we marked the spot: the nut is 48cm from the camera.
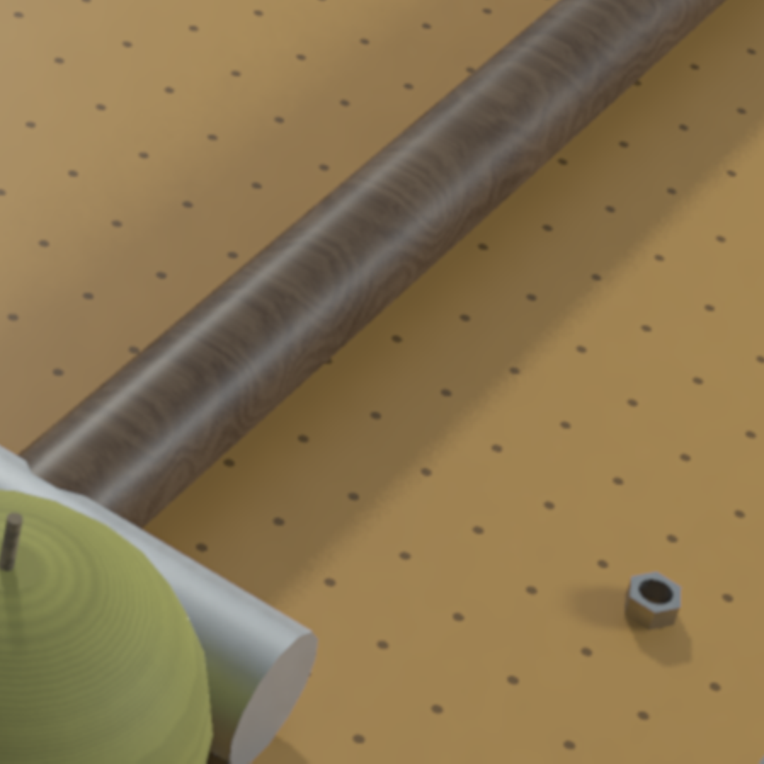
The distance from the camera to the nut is 48cm.
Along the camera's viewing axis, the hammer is 49cm out.
